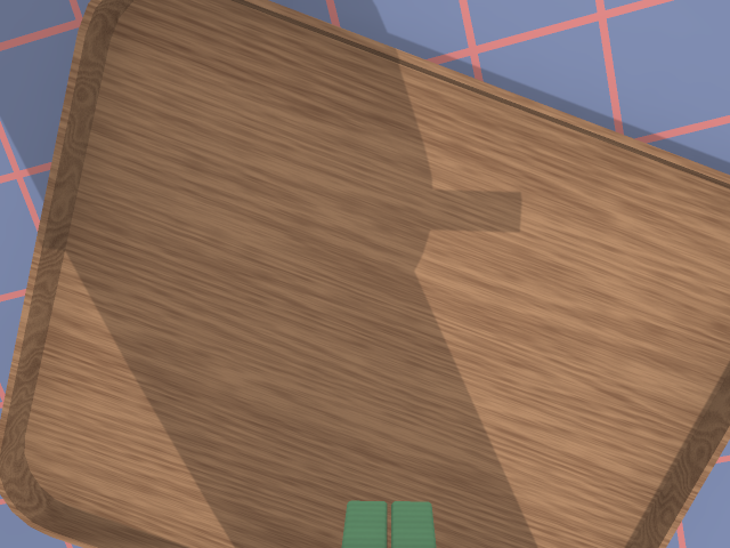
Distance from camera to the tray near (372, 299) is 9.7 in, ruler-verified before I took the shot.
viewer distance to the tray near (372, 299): 9.7 in
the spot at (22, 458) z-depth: 11.1 in
